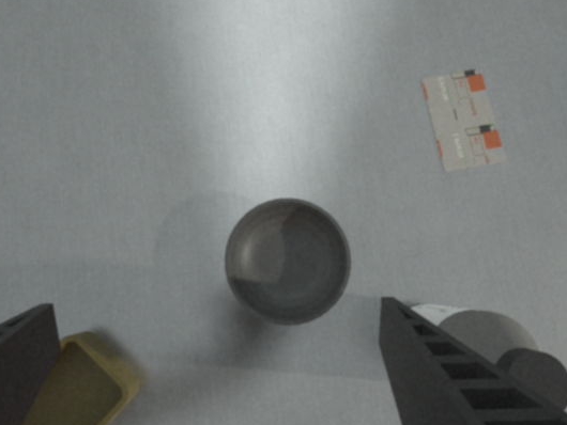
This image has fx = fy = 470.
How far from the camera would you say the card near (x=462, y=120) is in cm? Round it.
41
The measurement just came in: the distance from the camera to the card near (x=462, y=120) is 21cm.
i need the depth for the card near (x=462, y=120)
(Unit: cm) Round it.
21
